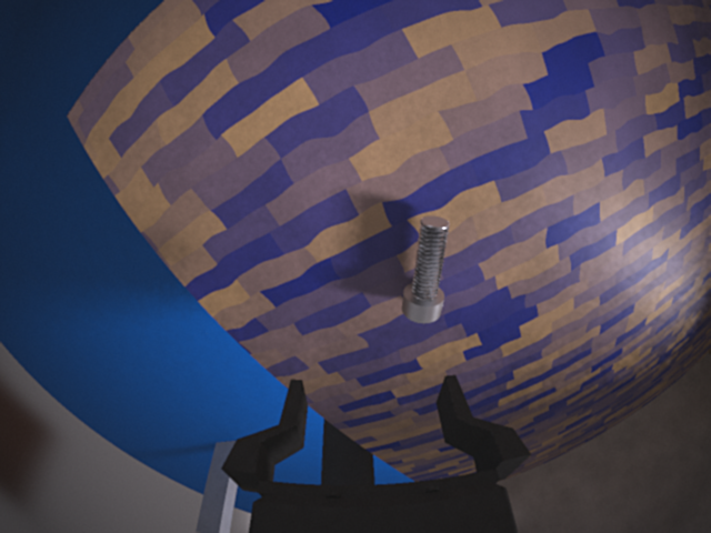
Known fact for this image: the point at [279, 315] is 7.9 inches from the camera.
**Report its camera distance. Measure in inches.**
7.9 inches

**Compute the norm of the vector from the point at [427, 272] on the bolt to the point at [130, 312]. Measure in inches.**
68.3 inches

